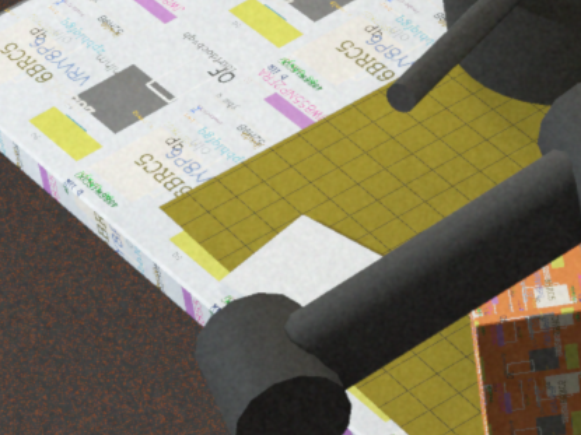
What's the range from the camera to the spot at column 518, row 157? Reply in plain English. The depth of the spot at column 518, row 157 is 2.3 metres.
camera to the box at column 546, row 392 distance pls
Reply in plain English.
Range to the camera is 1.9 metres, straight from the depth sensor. The depth of the box at column 546, row 392 is 1.9 metres.
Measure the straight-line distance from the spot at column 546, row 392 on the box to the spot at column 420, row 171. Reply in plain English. The distance from the spot at column 546, row 392 on the box to the spot at column 420, row 171 is 0.4 metres.
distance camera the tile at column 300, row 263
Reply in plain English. The tile at column 300, row 263 sits 2.2 metres from the camera.
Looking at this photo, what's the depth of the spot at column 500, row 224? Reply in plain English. The range from the camera to the spot at column 500, row 224 is 1.5 metres.
